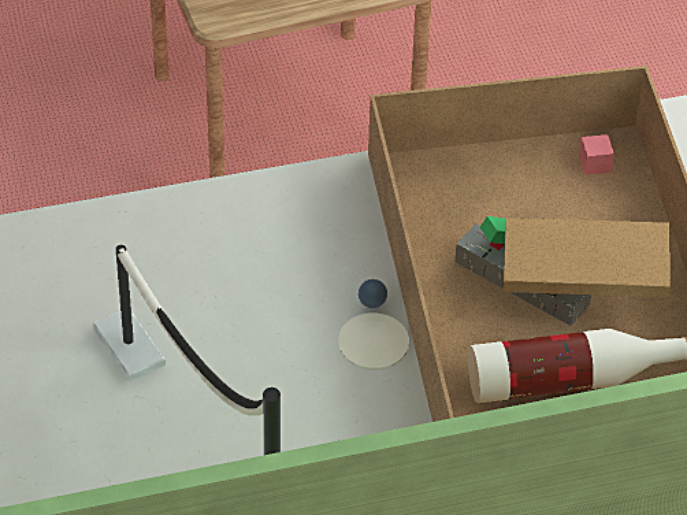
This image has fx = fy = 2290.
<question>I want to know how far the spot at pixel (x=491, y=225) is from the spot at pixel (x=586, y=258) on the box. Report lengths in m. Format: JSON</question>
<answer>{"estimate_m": 0.14}</answer>
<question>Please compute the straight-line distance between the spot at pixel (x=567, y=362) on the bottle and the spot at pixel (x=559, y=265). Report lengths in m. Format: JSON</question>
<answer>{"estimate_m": 0.15}</answer>
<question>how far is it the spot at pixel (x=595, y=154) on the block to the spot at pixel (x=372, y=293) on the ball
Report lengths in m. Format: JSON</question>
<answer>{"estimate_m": 0.41}</answer>
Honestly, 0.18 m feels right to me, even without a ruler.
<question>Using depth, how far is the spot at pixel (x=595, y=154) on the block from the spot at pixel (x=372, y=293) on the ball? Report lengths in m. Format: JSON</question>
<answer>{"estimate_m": 0.41}</answer>
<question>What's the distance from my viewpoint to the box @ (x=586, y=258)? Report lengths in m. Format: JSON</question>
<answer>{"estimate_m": 3.04}</answer>
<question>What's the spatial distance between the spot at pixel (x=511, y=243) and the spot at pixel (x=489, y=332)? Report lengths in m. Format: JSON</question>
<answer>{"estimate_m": 0.12}</answer>
